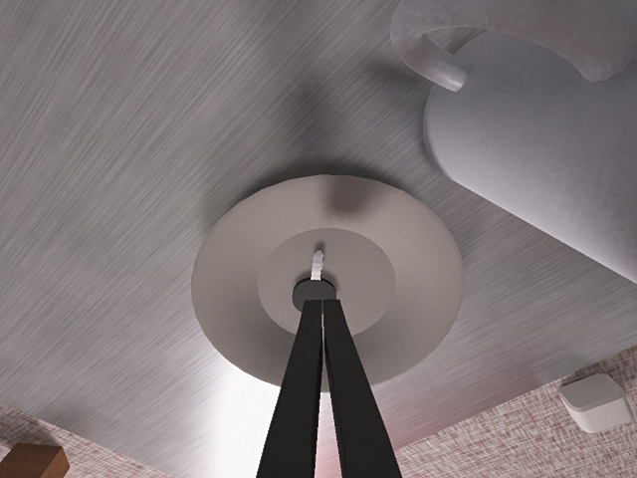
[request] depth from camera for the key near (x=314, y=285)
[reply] Approximately 16.7 cm.
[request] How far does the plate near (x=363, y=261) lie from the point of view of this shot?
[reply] It's roughly 16.3 cm from the lens.
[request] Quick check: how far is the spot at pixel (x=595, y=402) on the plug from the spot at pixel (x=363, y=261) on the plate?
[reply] I get 21.8 cm.
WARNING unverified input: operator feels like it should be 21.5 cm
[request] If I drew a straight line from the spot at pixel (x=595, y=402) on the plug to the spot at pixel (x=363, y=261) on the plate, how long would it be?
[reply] Around 21.8 cm.
